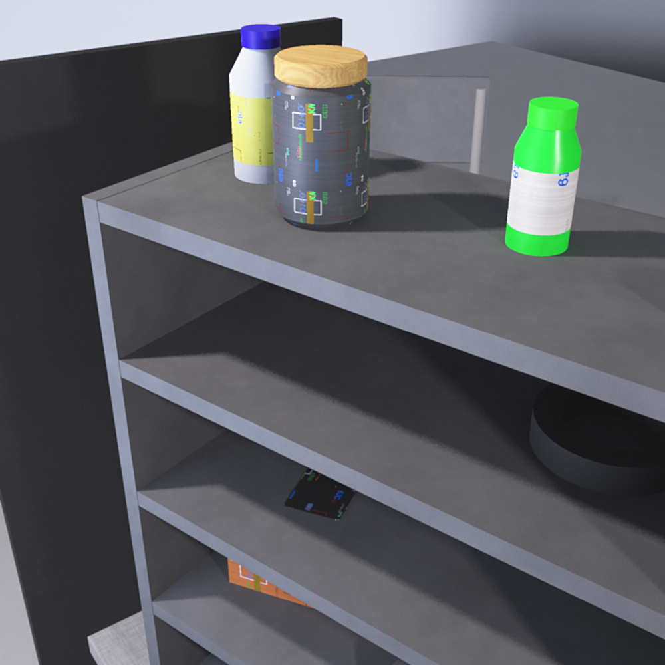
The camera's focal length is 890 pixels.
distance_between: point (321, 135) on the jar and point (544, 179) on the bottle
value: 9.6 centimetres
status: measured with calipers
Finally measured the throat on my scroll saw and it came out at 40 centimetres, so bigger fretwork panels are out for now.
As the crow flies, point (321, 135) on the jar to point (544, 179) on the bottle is 9.6 centimetres.
